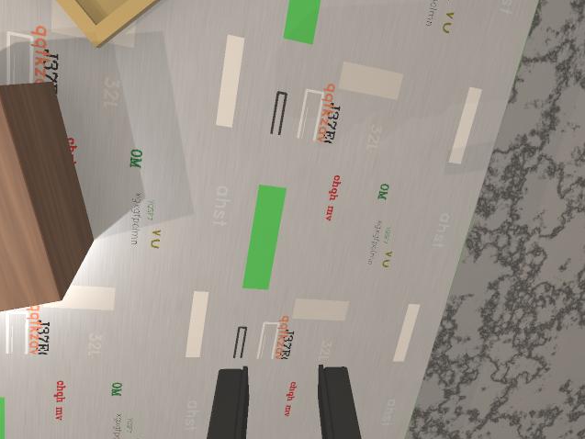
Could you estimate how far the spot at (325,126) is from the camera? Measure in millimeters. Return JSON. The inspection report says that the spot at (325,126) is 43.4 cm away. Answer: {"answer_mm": 434}
